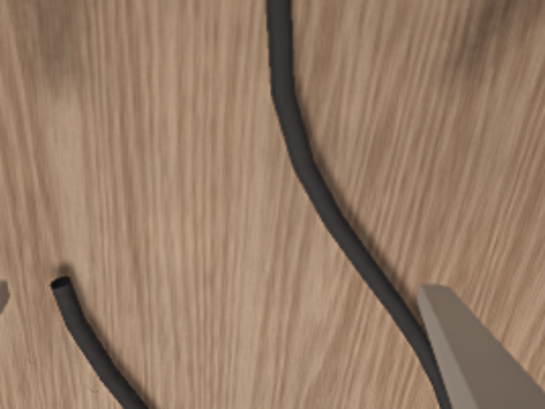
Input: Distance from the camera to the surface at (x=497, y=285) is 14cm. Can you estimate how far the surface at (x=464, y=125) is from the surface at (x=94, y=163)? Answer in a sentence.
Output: I get 8cm.
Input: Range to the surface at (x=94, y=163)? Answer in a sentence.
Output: It's 12cm away.
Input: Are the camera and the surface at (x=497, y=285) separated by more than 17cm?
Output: No.
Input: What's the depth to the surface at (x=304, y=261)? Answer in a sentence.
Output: The camera is 13cm from the surface at (x=304, y=261).
